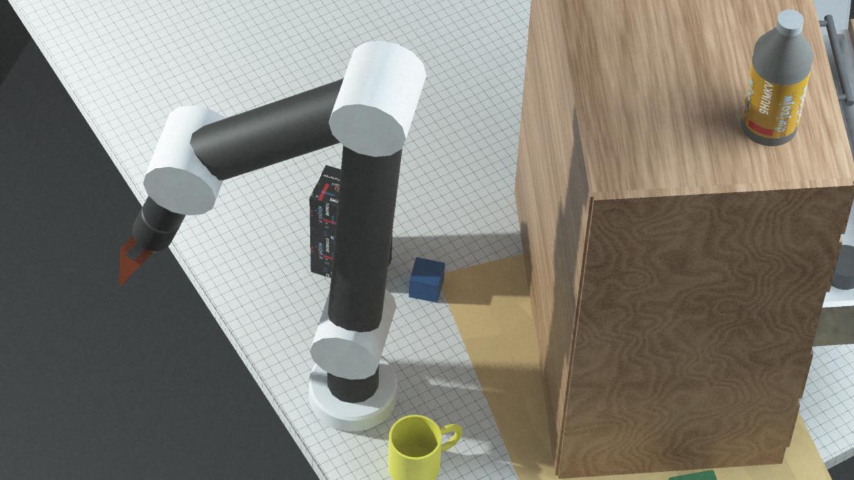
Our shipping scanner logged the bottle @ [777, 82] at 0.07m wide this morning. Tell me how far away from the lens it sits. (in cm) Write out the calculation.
Real span = 7.0 cm (from the question)
Opposite edges: (749, 72), (807, 83)
Apparent span = √((807 − 749)² + (83 − 72)²) = 59 px
Focal length ≈ 2550 px
Depth = focal length × real span ÷ apparent span = 2550 × 7.0 ÷ 59 = 302.5 cm
